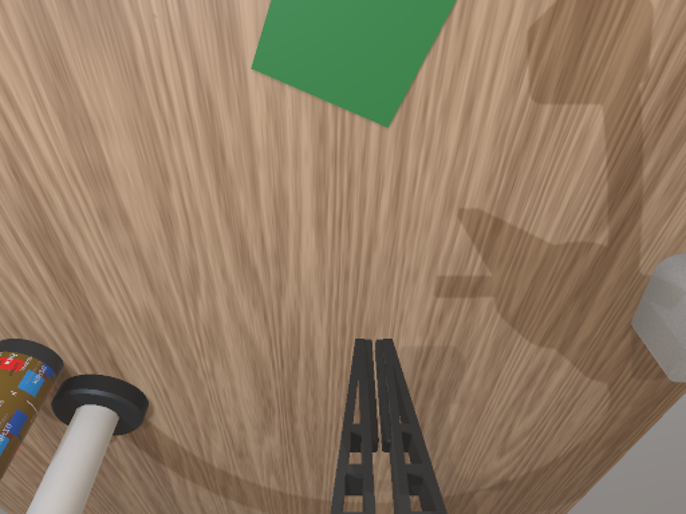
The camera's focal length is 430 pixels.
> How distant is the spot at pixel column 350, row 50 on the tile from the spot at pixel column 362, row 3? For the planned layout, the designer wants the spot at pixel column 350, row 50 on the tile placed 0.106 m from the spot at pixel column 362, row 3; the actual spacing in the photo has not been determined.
roughly 0.024 m
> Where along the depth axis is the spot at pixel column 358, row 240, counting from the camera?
It's 0.33 m away.
